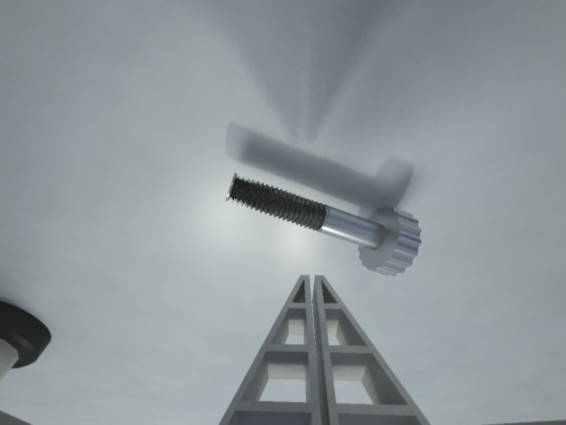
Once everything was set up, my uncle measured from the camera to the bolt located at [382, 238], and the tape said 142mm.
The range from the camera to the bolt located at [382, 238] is 142mm.
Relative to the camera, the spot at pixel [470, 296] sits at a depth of 208mm.
